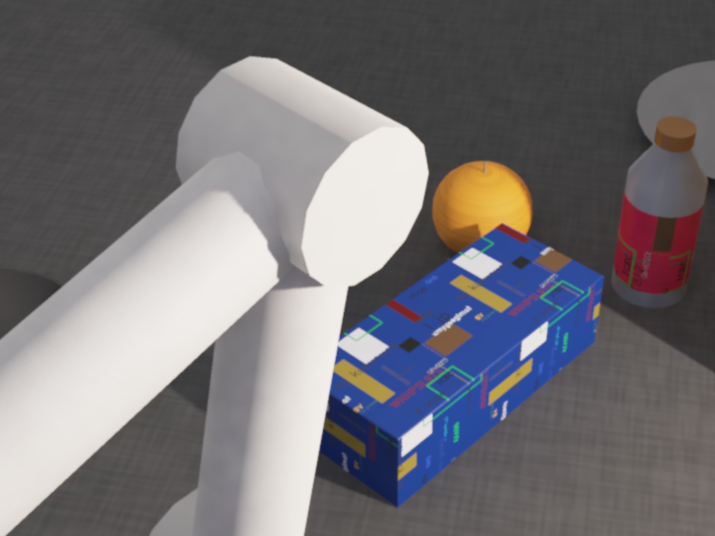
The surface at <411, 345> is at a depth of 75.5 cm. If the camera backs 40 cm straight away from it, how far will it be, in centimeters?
115.5 cm.
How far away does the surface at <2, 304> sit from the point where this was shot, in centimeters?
86.4 cm.
